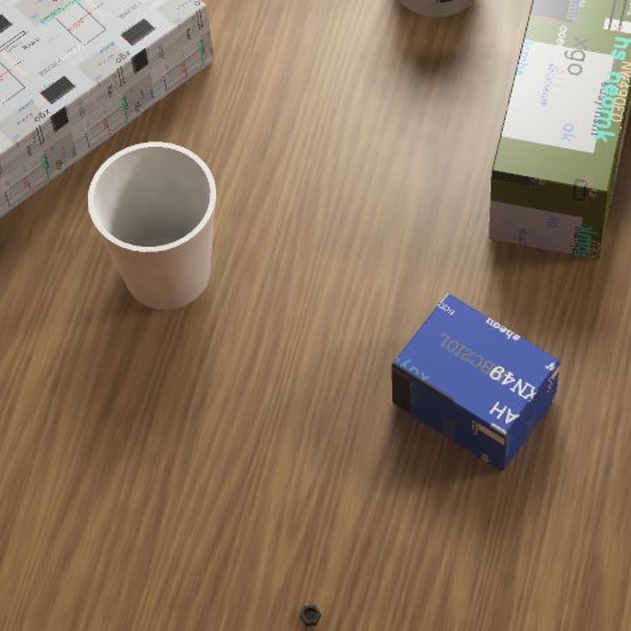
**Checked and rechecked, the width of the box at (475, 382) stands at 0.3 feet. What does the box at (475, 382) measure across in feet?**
0.3 feet

